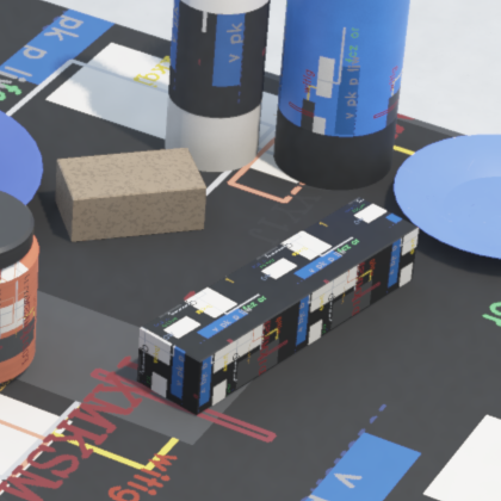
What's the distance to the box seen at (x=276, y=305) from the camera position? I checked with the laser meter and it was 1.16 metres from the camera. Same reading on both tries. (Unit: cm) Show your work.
Distance ~ 116.0 cm (given)
No estimate is needed, so the answer is 116.0 cm.
